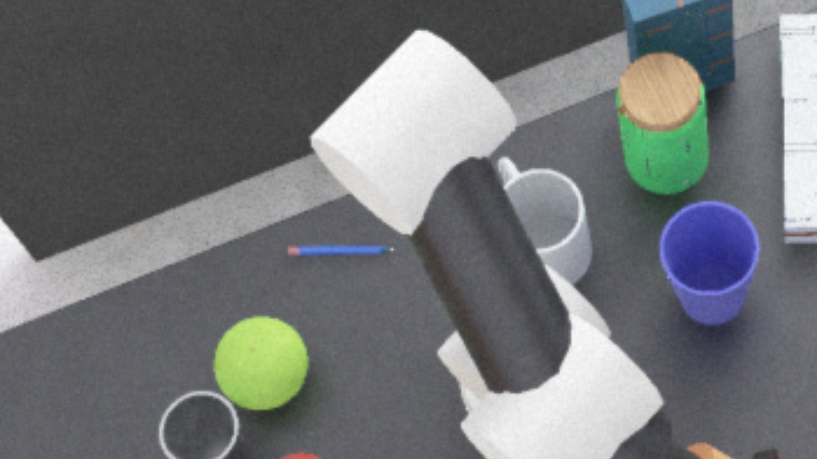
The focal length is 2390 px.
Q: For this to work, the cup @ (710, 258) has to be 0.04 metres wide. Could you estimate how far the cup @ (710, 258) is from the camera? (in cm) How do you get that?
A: Actual span ≈ 8.0 cm
Edge pixels: (663, 263), (754, 263)
Apparent span = 754 - 663 = 91 px
Depth = focal length * actual span / apparent span = 2390 * 8.0 / 91 = 210.1 cm
